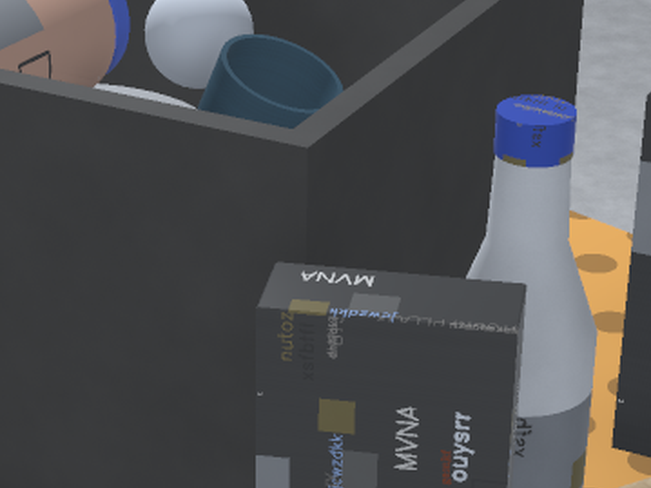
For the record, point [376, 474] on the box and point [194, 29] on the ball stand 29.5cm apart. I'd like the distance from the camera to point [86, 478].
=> Approximately 75.4cm
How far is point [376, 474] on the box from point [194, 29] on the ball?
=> 29.5cm
